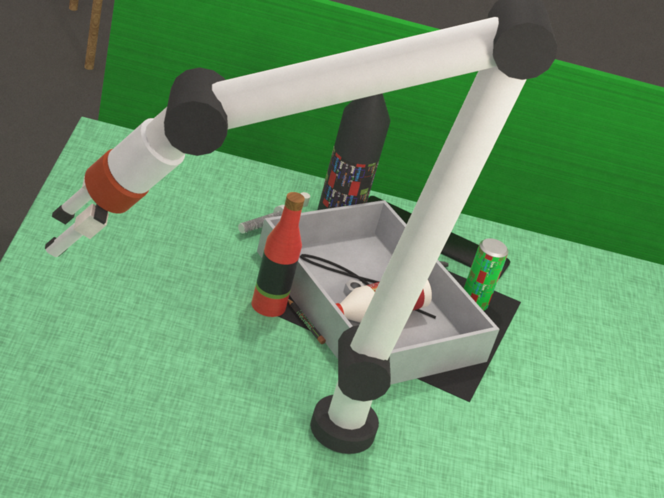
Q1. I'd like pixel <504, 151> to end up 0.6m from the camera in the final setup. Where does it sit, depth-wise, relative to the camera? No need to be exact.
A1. 2.8m.

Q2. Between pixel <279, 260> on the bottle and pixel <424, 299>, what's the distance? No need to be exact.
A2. 0.3m.

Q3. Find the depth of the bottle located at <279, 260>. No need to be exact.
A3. 2.2m.

